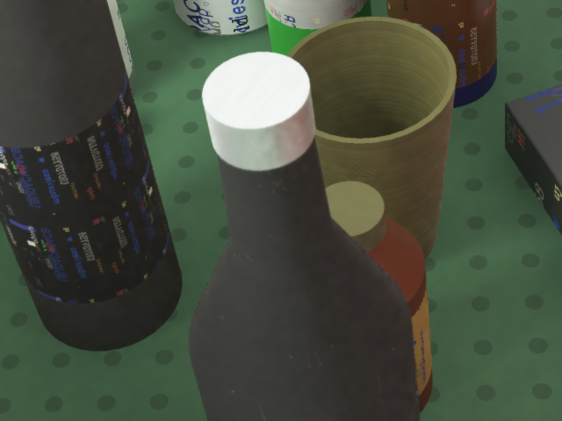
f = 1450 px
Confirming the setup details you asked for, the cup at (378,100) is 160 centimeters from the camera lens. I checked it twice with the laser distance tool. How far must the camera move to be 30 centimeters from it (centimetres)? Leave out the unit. 130
